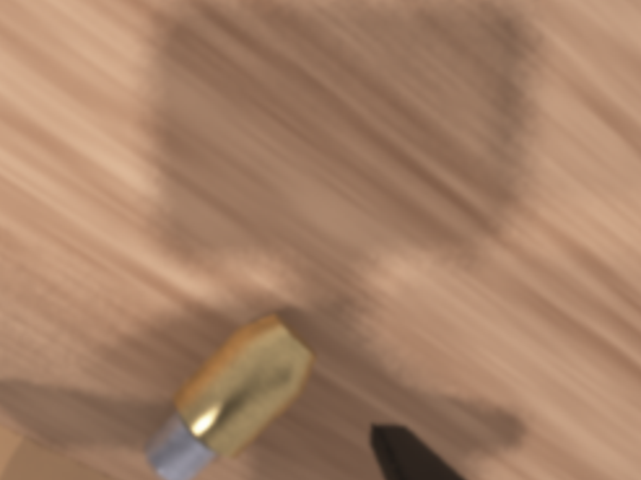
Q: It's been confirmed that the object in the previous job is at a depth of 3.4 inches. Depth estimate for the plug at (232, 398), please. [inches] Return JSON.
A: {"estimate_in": 5.8}
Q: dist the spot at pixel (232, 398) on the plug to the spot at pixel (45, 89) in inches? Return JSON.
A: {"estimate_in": 2.7}
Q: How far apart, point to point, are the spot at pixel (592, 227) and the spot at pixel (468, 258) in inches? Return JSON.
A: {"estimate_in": 1.1}
